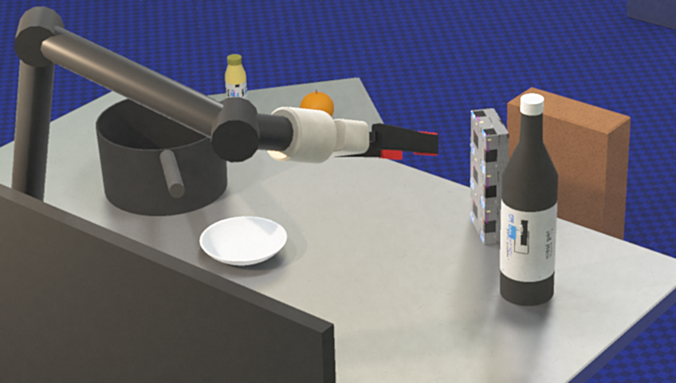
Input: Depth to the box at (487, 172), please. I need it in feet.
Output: 8.2 feet
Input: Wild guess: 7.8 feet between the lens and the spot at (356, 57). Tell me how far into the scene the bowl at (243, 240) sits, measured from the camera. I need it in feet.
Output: 8.5 feet
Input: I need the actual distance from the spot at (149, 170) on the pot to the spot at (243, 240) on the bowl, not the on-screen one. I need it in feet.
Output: 0.6 feet
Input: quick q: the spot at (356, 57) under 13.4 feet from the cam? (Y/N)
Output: N
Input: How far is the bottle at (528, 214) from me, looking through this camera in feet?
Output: 7.7 feet
